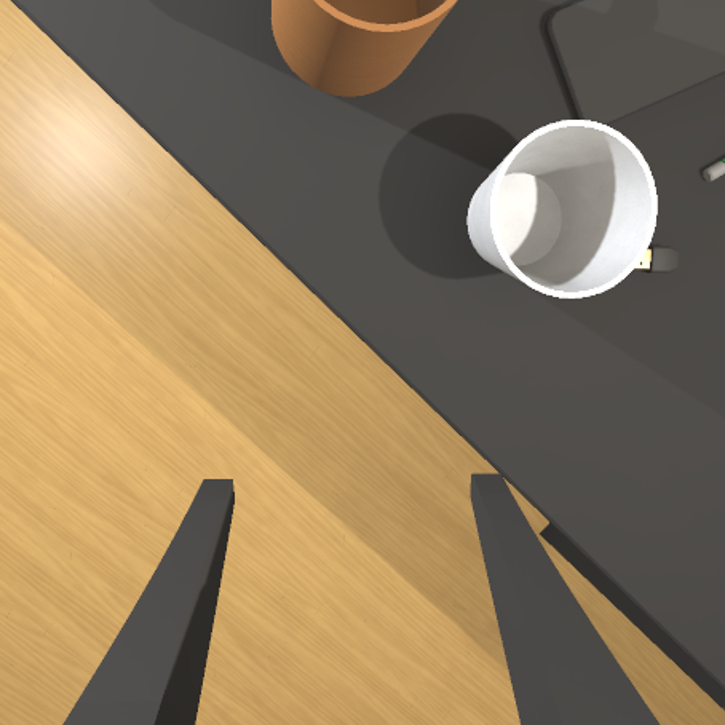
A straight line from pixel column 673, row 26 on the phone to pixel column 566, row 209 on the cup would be 12.5 centimetres long.
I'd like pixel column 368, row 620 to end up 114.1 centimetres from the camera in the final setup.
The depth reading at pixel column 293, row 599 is 111.9 centimetres.
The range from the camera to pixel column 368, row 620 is 114.4 centimetres.
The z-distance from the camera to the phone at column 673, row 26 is 41.1 centimetres.
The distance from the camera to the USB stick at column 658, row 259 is 42.9 centimetres.
